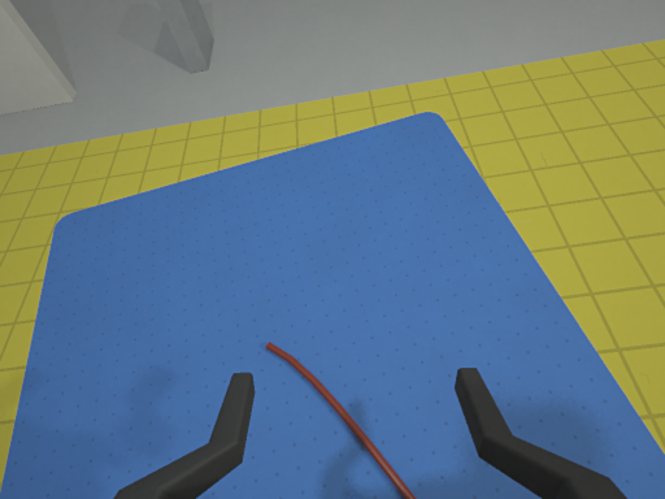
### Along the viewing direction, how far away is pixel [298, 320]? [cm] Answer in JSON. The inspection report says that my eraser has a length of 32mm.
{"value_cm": 28.3}

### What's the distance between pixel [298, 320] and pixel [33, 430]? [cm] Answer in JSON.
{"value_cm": 17.9}

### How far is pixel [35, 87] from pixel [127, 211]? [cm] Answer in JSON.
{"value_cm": 206.1}

